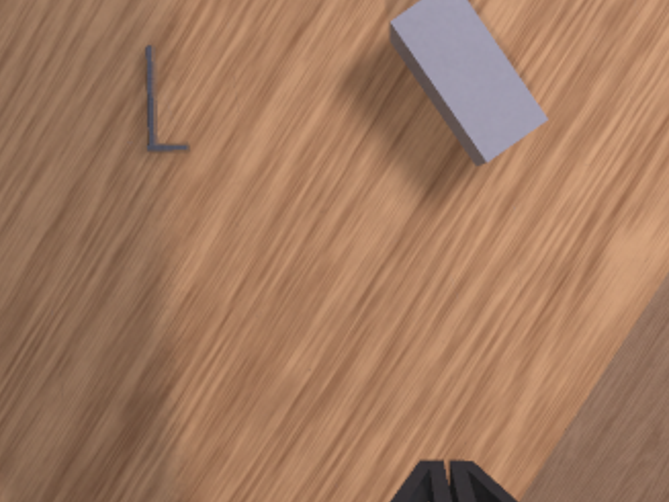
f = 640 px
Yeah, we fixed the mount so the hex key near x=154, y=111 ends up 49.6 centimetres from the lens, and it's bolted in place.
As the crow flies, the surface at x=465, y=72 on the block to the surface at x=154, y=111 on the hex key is 23.4 centimetres.
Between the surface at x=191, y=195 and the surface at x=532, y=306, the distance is 27.8 centimetres.
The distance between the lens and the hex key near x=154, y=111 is 49.6 centimetres.
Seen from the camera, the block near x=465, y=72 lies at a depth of 42.9 centimetres.
